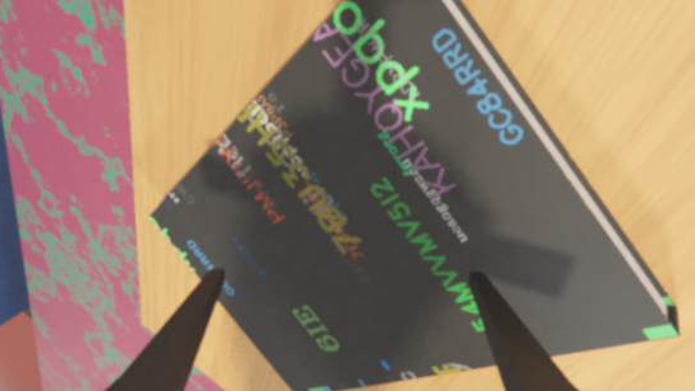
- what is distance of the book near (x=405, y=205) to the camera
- The depth is 156 mm.
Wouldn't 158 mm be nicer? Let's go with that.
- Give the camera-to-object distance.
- Its depth is about 156 mm.
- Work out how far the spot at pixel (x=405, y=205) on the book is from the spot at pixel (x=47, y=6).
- Around 215 mm.
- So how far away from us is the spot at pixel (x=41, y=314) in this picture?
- Depth: 508 mm.
